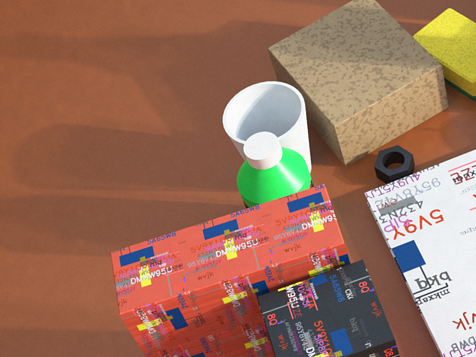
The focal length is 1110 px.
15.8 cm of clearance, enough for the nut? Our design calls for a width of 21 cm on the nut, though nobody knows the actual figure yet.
Yep
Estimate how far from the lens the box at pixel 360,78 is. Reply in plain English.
Somewhere near 103.3 cm.
